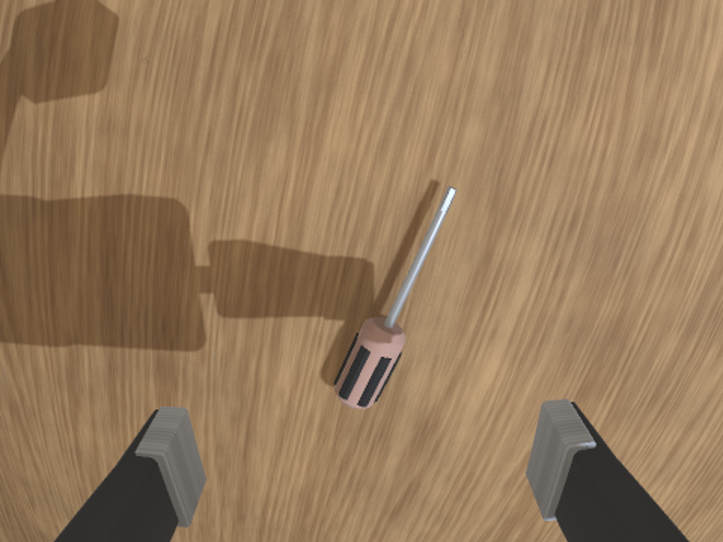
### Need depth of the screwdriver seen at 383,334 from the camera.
19.7 cm

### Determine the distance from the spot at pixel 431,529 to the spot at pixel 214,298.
19.2 cm

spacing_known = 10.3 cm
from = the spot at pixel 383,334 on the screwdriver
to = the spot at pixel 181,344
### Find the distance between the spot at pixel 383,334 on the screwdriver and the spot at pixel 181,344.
10.3 cm

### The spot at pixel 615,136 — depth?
18.2 cm

